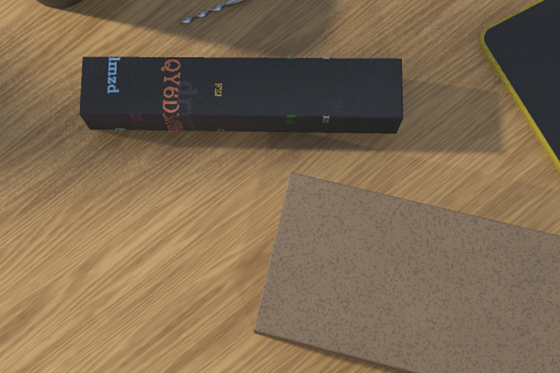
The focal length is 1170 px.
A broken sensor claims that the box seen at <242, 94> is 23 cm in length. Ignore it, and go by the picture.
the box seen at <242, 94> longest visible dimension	19.7 cm.
